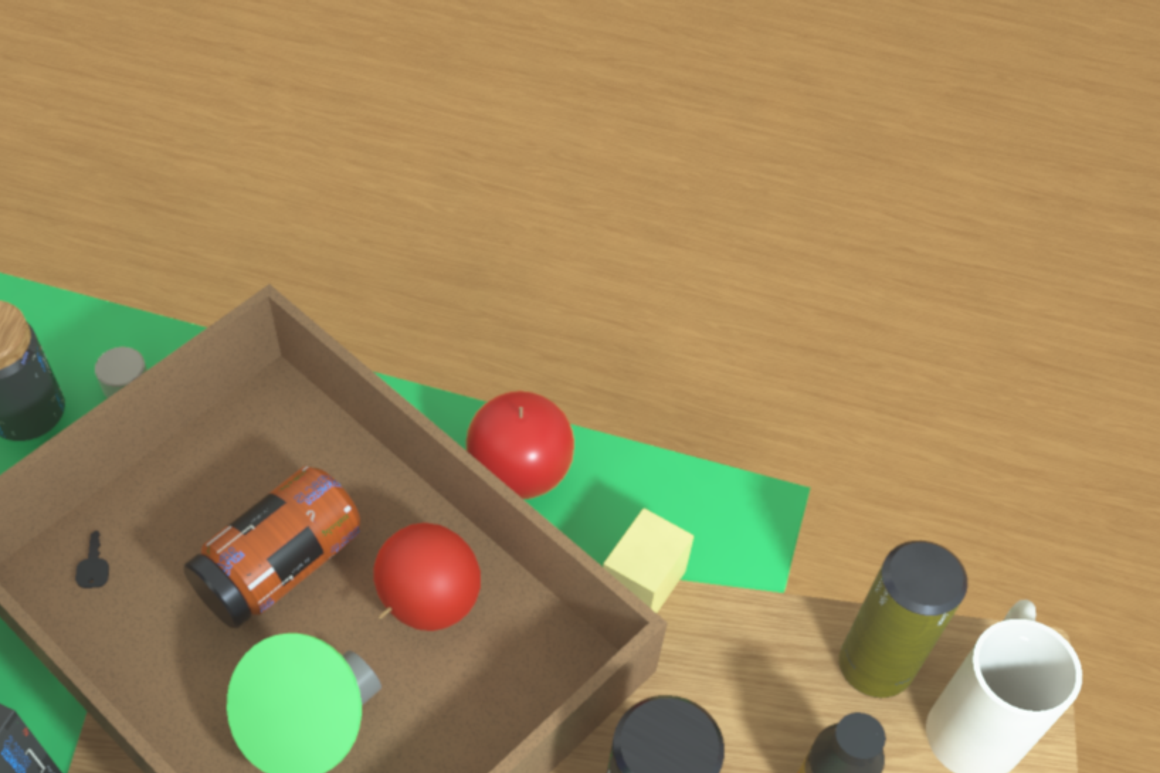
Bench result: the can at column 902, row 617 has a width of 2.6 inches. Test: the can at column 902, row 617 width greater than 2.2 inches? yes
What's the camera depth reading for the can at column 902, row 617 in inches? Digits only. 44.1
